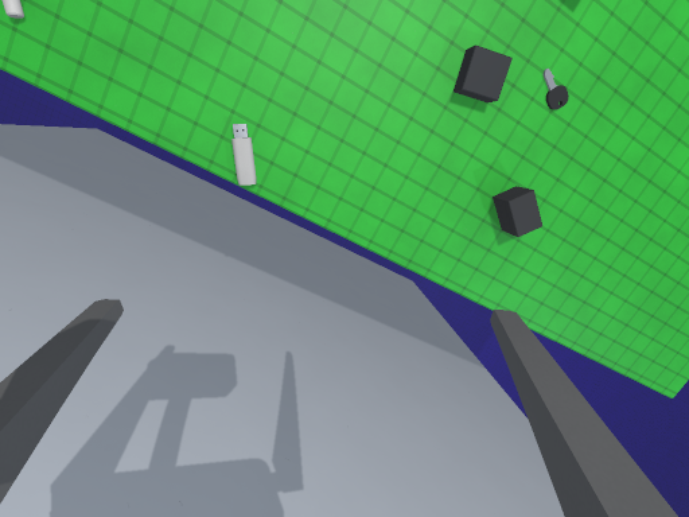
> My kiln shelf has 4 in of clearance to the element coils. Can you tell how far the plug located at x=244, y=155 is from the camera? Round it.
13 in.
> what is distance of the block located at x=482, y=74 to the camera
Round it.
13 in.
